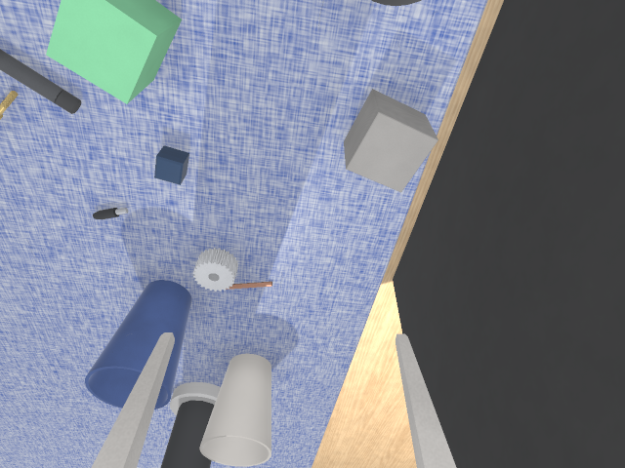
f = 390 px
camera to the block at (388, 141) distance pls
27.1 cm from the camera.
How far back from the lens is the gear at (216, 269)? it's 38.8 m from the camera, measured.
About 38.8 cm, going by the photo. Is 38.8 m a typo?
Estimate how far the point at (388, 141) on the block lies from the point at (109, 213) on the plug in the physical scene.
26.4 cm or so.
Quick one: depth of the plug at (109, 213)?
It's 36.5 cm away.
